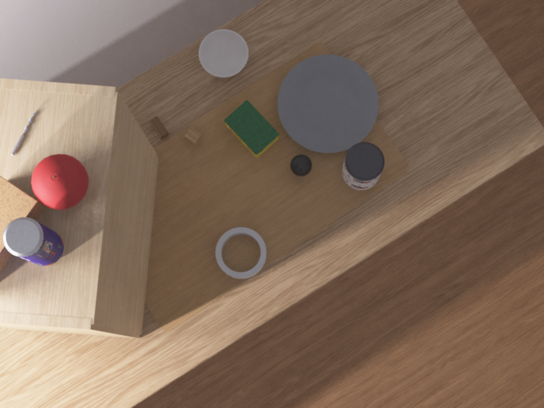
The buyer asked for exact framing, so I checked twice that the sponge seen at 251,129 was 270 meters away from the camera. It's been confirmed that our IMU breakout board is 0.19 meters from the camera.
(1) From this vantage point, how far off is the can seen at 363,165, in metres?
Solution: About 1.91 meters
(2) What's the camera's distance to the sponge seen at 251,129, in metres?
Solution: Roughly 2 meters. The 270 meters figure must have the wrong number or unit.
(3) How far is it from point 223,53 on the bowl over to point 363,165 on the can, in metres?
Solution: About 0.38 meters
